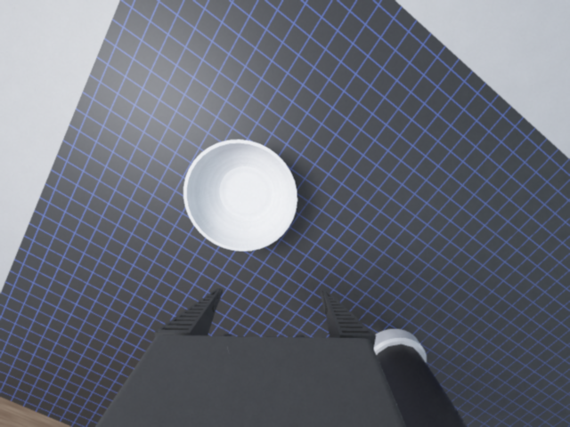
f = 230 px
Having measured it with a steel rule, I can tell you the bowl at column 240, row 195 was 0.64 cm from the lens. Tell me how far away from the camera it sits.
Roughly 28.9 cm. The 0.64 cm figure must have the wrong number or unit.
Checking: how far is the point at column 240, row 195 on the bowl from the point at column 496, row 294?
Around 39.6 cm.
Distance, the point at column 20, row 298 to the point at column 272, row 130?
Roughly 44 cm in a straight line.
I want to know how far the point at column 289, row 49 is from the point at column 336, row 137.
About 10.9 cm, straight-line.
